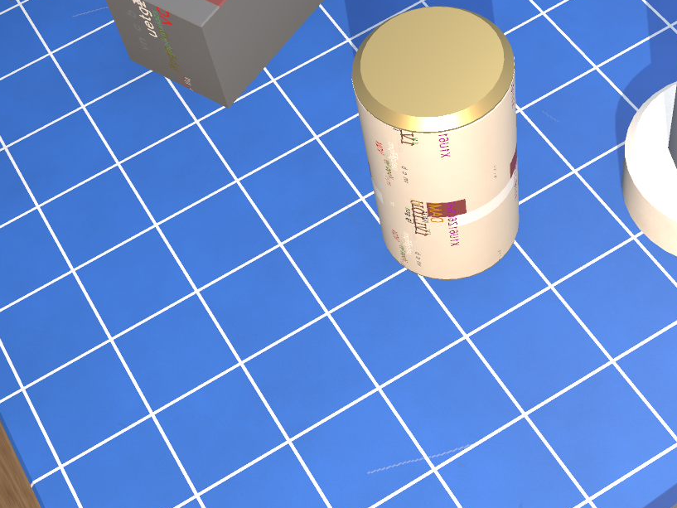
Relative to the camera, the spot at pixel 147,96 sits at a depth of 26.9 in.
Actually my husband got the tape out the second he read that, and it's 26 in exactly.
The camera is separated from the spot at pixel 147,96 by 26 in.
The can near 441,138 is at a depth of 19.1 in.
